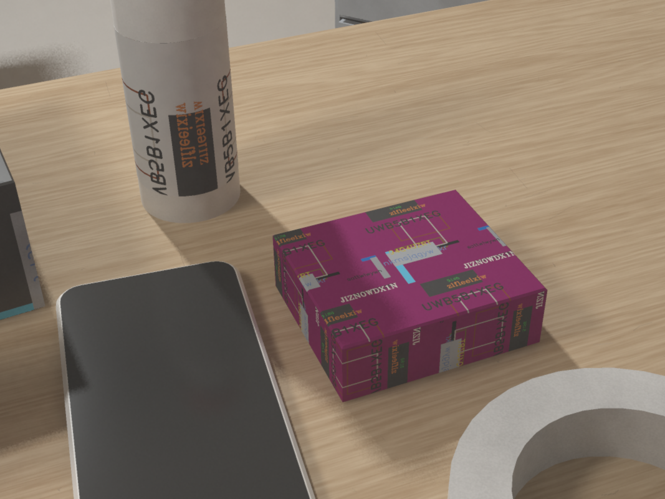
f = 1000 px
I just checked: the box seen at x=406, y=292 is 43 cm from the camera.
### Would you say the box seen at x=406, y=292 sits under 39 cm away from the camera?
No.

